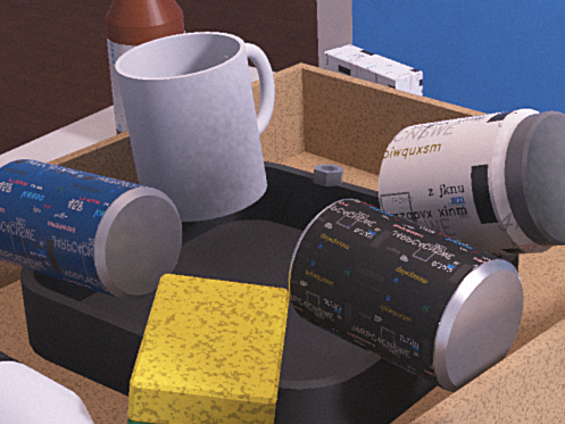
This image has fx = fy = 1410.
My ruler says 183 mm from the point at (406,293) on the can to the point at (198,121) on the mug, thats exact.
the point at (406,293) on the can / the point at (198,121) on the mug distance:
183 mm
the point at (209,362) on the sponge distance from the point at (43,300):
140 mm
